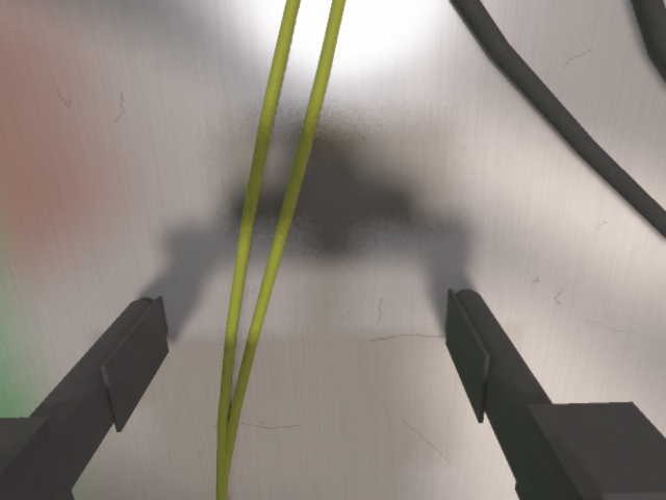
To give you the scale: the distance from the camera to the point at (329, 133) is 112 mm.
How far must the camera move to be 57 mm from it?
55 mm
